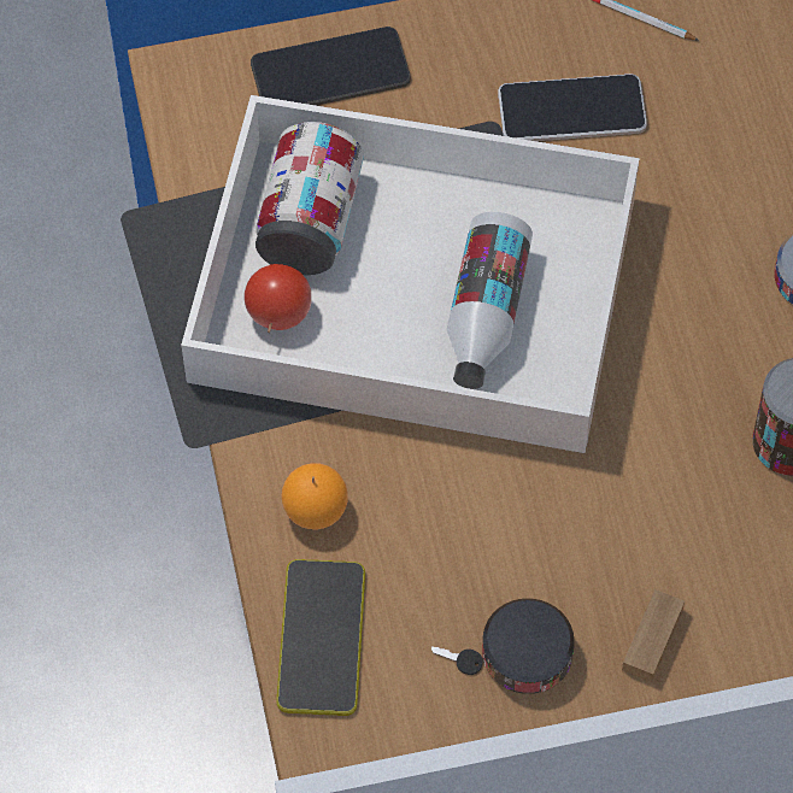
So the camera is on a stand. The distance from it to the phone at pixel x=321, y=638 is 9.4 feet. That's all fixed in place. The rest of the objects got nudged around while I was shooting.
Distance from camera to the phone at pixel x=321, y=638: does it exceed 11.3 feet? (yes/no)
No
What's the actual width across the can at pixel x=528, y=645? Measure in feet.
0.3 feet
